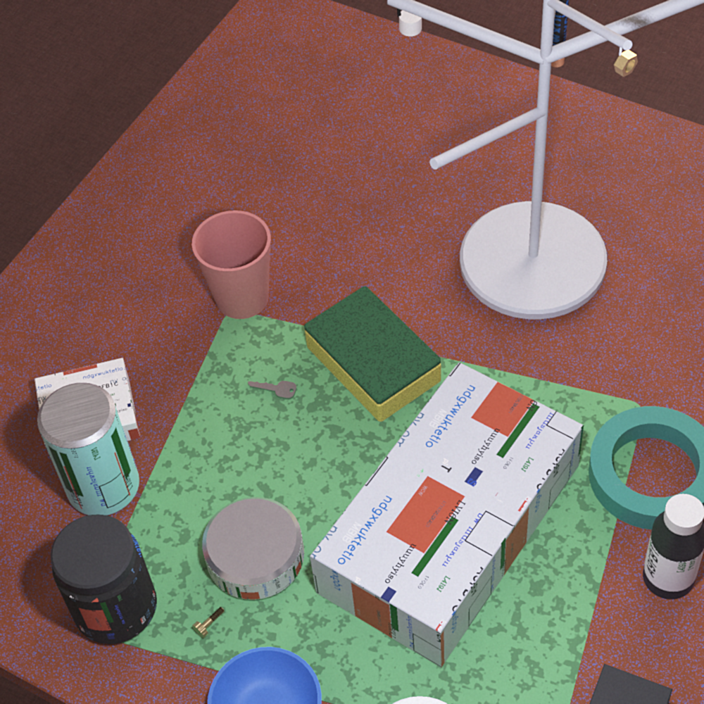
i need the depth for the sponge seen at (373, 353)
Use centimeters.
136.2 cm

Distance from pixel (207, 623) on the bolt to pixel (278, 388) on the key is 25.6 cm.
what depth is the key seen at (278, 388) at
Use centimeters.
143.7 cm

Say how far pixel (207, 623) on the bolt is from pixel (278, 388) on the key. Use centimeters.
25.6 cm

